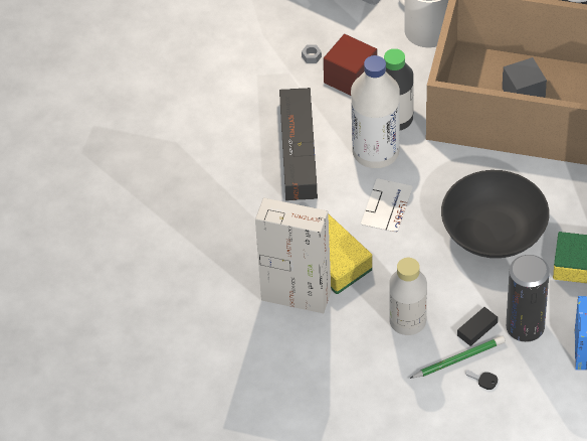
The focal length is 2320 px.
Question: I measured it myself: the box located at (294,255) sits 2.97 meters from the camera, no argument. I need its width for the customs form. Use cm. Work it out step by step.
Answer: Depth = 297.0 cm (your figure)
Endpoints: (258, 256), (329, 253)
Size in the image = sqrt((329 - 258)^2 + (256 - 253)^2) = 71 px
True size = depth * size in the image / focal length = 297.0 * 71 / 2320 = 9.1 cm
